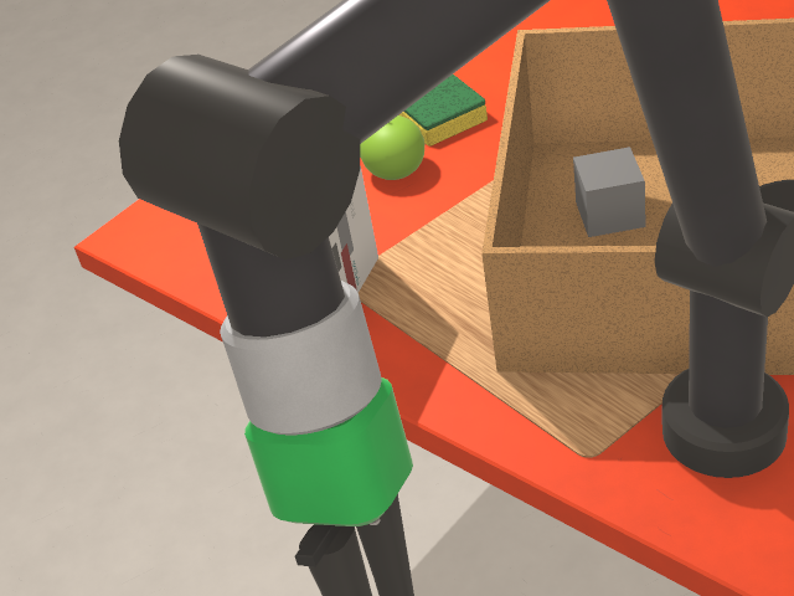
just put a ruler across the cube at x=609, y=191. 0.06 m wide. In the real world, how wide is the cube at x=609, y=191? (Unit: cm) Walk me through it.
Actual size ~ 6.0 cm (your figure)
Answer: 6.0 cm
